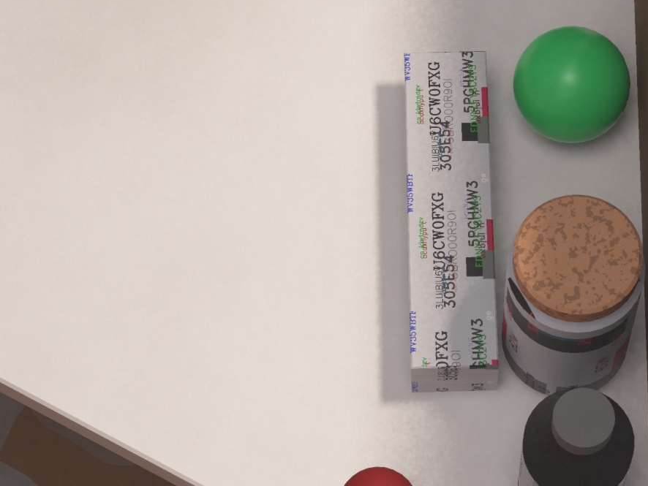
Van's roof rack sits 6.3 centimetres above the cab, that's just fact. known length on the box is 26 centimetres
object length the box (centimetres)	26
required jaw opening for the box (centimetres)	6
